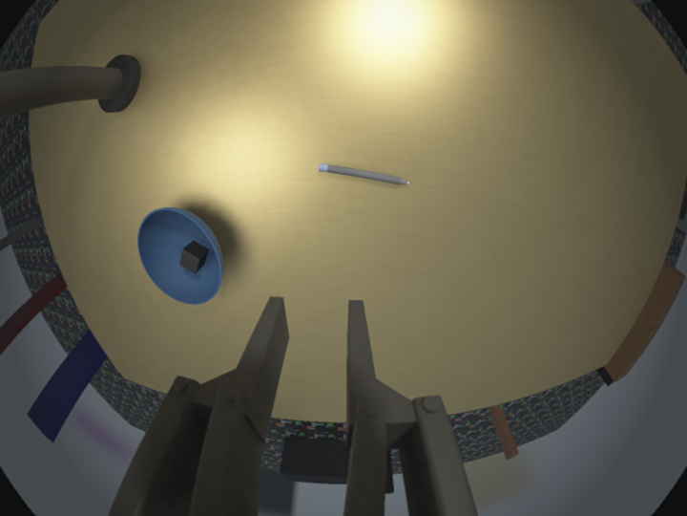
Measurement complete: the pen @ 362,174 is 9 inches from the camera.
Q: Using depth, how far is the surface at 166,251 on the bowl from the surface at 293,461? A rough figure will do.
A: roughly 86 inches
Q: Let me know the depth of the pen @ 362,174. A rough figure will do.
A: 9 inches
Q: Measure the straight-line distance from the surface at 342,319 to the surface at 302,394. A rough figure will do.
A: roughly 8 inches
